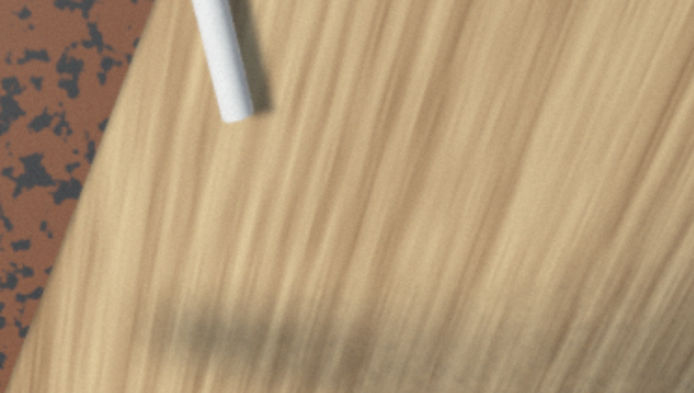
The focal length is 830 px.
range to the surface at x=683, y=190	14 centimetres
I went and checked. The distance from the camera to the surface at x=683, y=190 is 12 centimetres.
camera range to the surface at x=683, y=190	12 centimetres
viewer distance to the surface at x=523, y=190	12 centimetres
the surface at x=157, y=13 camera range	10 centimetres
